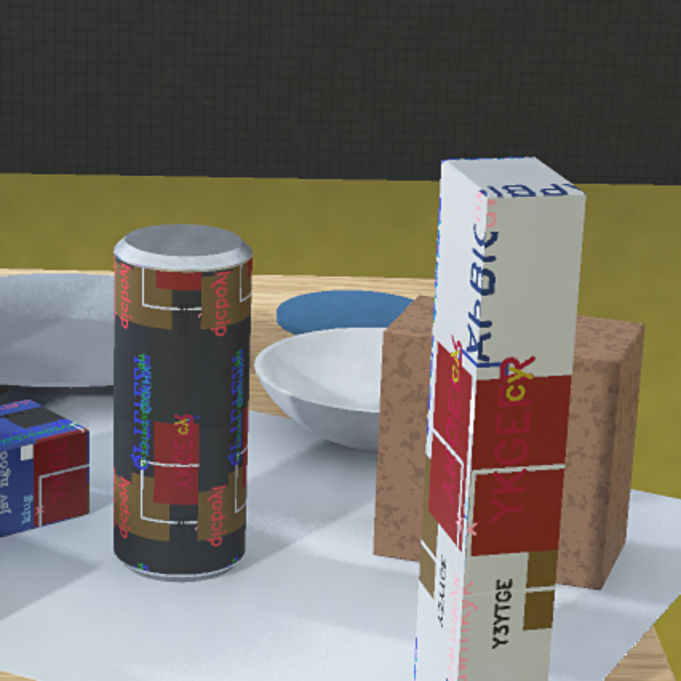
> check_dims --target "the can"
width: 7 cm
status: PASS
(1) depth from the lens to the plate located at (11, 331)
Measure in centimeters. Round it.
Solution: 162 cm.
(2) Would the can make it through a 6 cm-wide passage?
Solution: No.
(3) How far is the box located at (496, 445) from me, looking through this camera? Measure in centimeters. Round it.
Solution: 104 cm.
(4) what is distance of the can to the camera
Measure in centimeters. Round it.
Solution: 121 cm.
